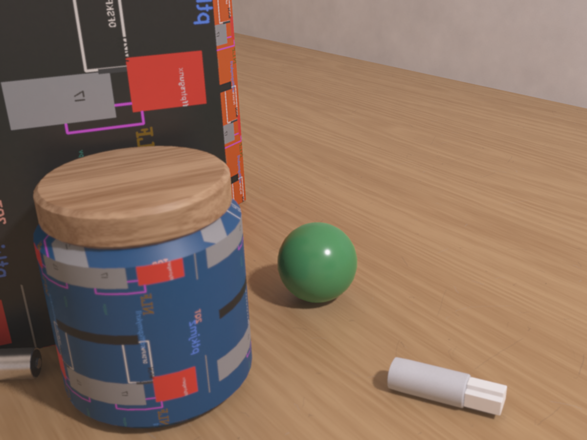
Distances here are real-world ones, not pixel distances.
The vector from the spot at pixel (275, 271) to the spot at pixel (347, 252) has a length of 66 millimetres.
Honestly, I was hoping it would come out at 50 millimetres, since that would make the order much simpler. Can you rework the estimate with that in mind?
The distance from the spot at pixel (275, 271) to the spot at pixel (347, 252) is 66 millimetres.
